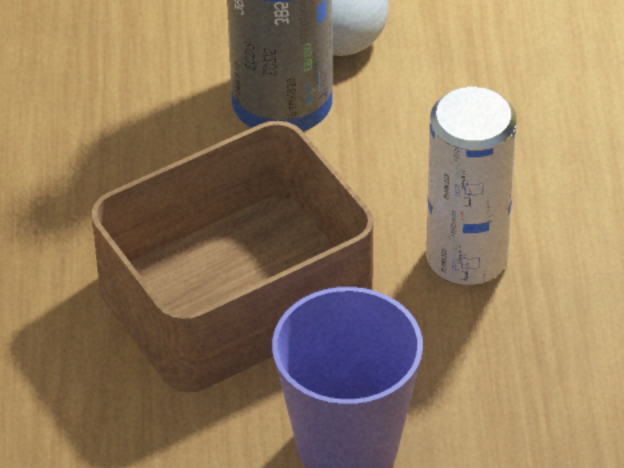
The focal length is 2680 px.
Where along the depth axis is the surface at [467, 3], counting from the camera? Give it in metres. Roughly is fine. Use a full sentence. The surface at [467, 3] has a depth from the camera of 1.9 m.
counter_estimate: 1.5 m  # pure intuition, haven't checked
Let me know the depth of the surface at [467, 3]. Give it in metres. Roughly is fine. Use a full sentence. Along the camera's viewing axis, the surface at [467, 3] is 1.9 m out.
